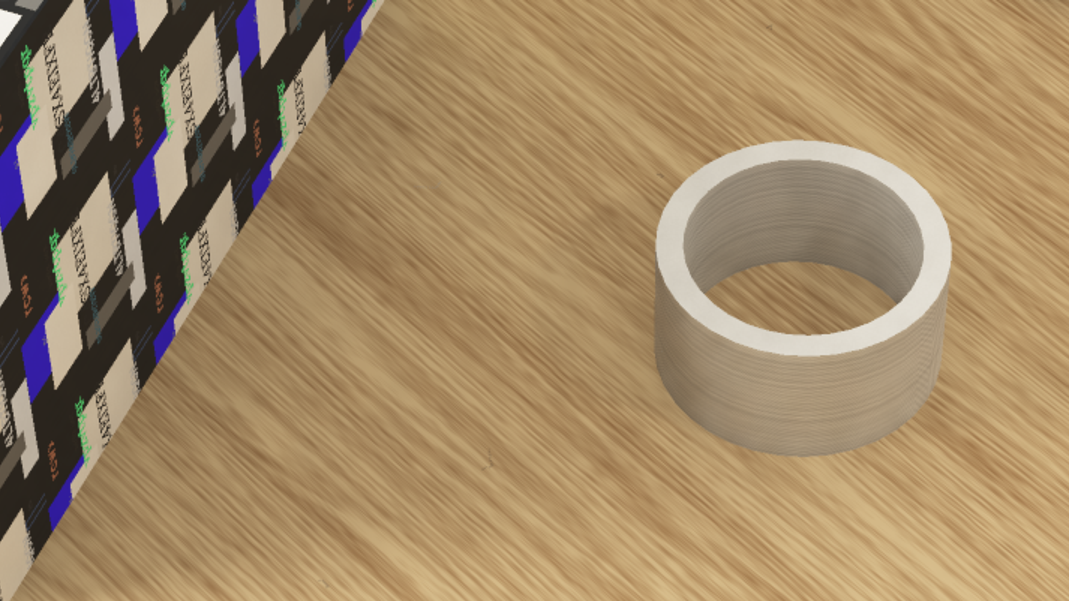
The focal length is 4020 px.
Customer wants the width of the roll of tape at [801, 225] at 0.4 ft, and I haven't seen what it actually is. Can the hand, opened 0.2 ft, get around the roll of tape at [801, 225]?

No.

